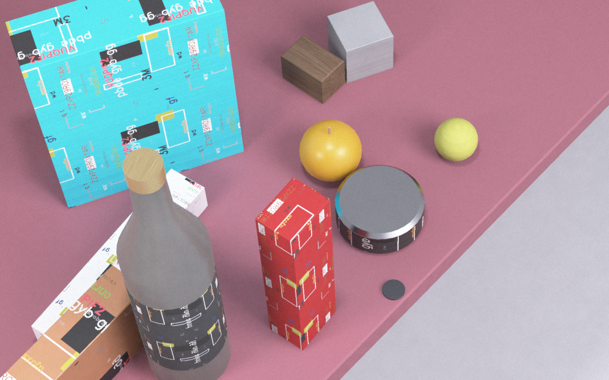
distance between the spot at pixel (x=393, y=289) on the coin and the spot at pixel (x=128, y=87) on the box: 309 millimeters
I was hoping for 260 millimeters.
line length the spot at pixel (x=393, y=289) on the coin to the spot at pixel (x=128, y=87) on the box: 309 millimeters
